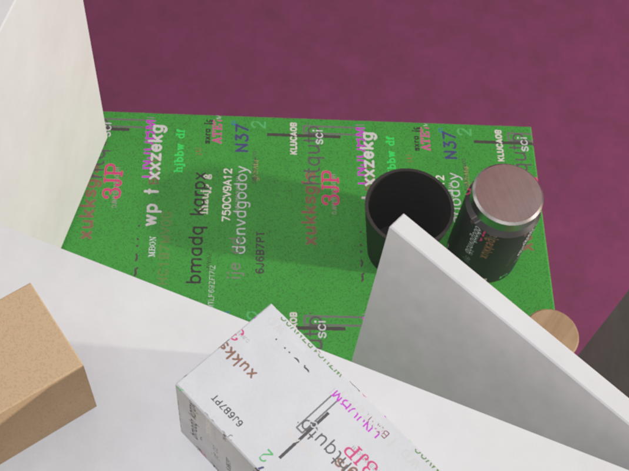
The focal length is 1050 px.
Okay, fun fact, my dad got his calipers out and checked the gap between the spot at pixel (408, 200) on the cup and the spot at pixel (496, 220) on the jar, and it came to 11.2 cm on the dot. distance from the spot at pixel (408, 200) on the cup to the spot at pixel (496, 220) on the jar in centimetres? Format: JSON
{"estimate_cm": 11.2}

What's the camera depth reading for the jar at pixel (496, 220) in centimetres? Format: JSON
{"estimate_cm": 90}

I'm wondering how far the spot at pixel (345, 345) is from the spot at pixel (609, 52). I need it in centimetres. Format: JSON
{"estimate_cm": 139.4}

